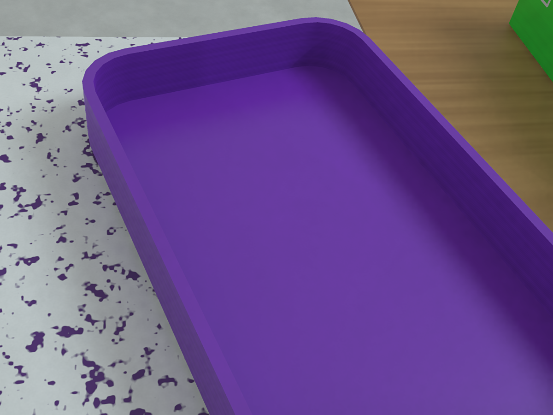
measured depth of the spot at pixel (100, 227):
241 mm.
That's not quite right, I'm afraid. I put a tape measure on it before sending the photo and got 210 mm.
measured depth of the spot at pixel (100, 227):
210 mm.
